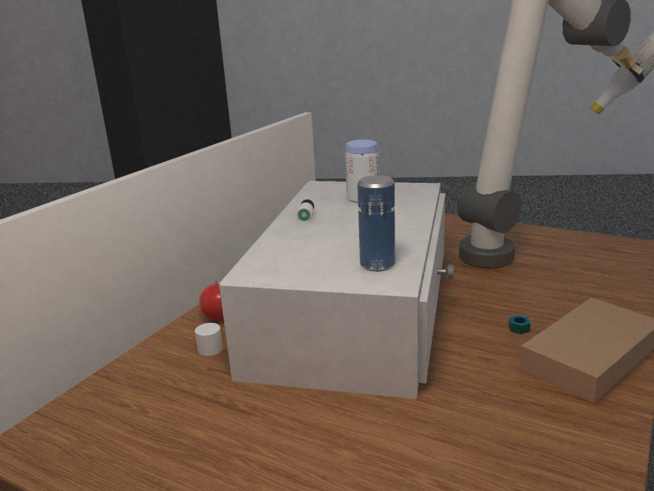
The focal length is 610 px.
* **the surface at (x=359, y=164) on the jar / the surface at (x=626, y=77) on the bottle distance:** 29.1 inches
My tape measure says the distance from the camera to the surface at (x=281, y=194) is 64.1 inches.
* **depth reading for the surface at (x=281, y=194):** 64.1 inches
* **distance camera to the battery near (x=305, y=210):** 43.5 inches
